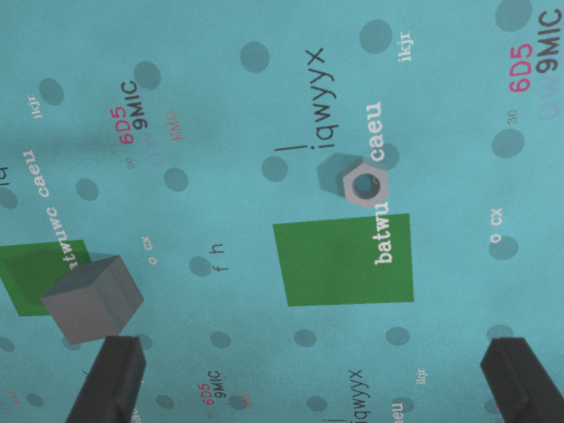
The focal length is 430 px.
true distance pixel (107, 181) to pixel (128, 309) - 7.2 cm.
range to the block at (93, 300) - 21.9 cm.
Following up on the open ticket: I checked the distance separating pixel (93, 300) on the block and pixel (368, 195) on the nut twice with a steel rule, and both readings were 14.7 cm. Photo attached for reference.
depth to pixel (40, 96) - 21.2 cm.
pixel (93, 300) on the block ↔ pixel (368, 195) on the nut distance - 14.7 cm.
